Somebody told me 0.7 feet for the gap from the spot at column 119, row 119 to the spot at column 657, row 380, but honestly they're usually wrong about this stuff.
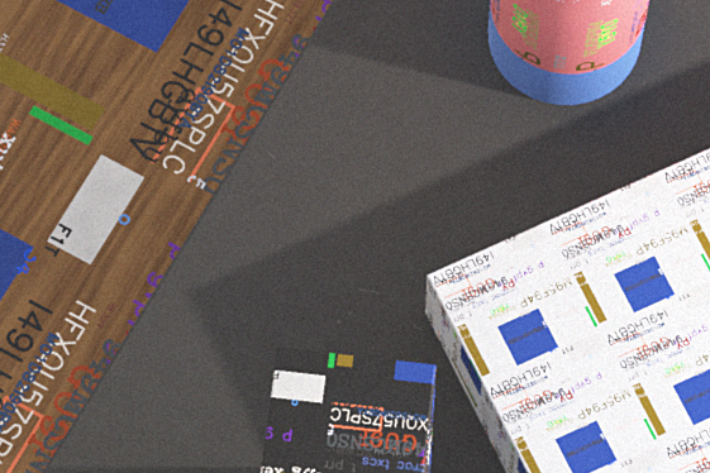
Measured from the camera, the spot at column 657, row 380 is 5.2 feet away.
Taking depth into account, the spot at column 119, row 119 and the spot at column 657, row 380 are 2.9 feet apart.
